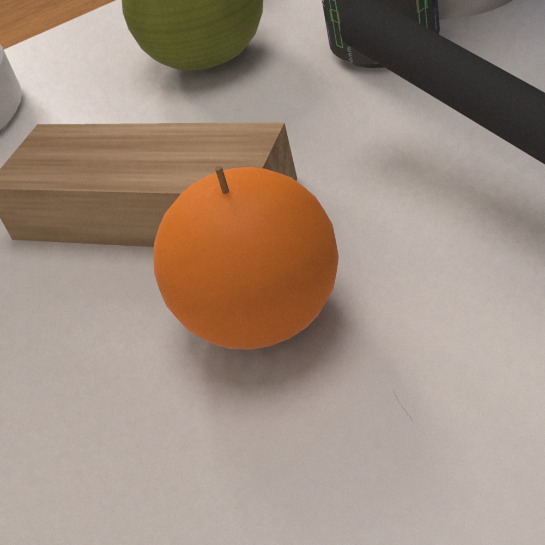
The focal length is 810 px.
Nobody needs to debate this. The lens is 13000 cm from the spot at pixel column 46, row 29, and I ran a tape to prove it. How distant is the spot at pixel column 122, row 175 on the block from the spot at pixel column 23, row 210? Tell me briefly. Close to 5.5 cm.
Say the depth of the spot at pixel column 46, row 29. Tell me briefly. It looks closer to 234.1 cm, so I'd double-check that 13000 cm.
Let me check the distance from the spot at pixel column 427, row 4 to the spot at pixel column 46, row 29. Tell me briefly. Looks like 212.6 cm.
